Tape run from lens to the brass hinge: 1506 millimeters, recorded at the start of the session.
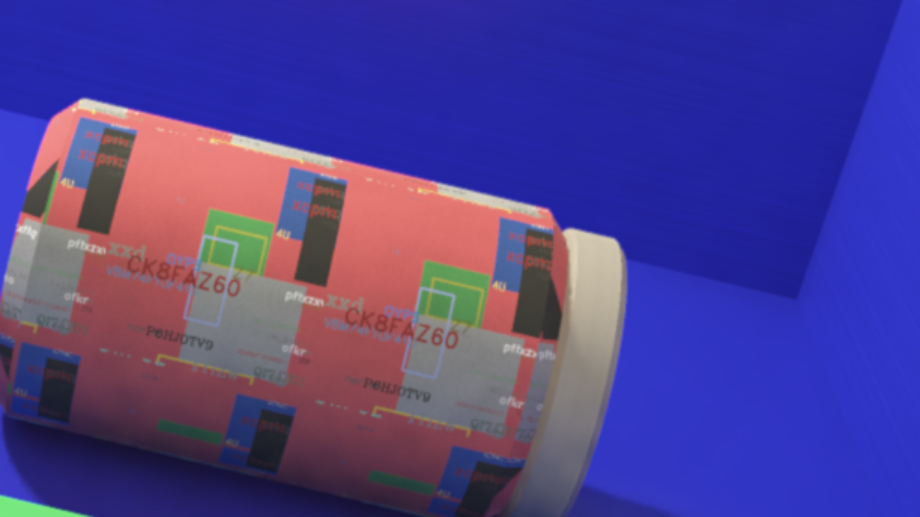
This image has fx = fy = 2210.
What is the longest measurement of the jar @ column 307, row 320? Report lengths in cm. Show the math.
Depth ≈ 52.6 cm
Edge pixels: (12, 250), (609, 392)
Apparent span = √((609 − 12)² + (392 − 250)²) = 614 px
Actual span = depth × apparent span ÷ focal length = 52.6 × 614 ÷ 2210 = 14.6 cm
